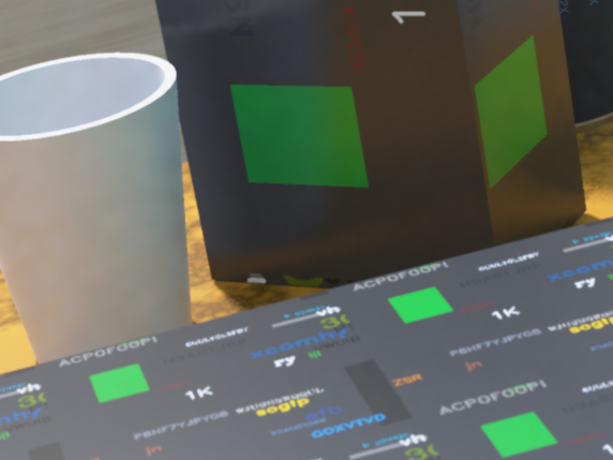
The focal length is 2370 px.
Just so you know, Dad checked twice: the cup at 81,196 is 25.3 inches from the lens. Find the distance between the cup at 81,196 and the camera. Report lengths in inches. 25.3
